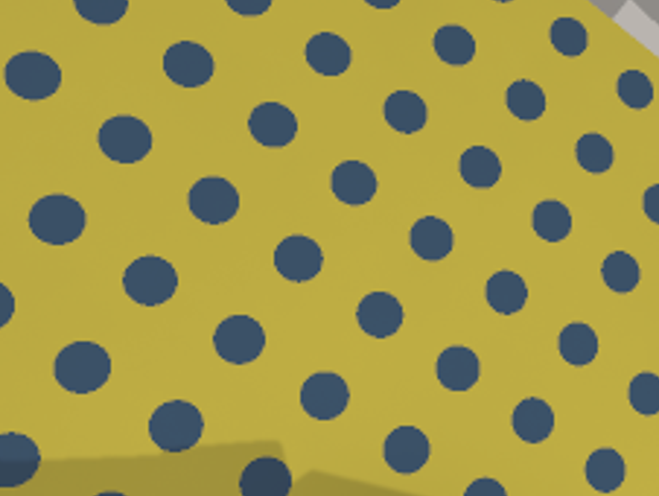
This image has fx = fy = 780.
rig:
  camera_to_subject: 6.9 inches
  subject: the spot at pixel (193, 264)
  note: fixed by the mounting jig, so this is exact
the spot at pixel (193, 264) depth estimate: 6.9 inches.
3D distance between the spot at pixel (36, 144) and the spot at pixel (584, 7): 5.2 inches.
